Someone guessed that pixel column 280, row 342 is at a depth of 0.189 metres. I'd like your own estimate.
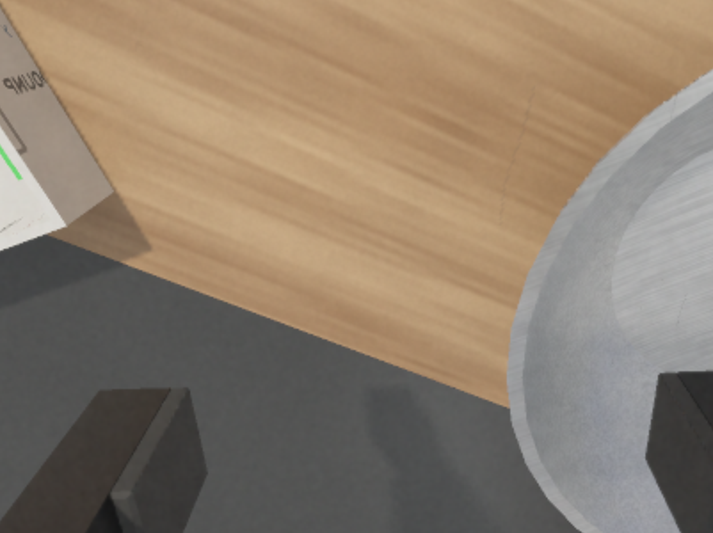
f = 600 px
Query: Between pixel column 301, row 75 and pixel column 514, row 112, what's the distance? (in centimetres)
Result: 4.8 centimetres
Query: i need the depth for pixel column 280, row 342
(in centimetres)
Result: 16.6 centimetres
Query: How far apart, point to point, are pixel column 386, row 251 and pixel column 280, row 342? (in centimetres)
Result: 4.1 centimetres
